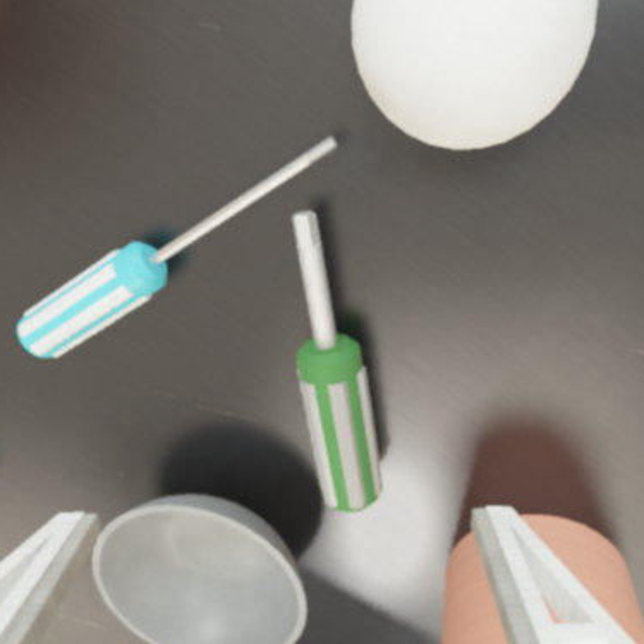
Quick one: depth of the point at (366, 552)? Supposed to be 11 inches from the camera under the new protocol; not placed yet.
10.5 inches
